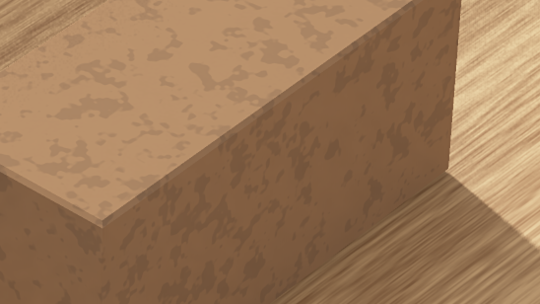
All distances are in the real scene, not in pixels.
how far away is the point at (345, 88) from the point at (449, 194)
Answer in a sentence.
The straight-line distance between the point at (449, 194) and the point at (345, 88) is 4.8cm.
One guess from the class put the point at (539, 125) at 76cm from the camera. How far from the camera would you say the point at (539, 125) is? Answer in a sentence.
The camera is separated from the point at (539, 125) by 81.1cm.
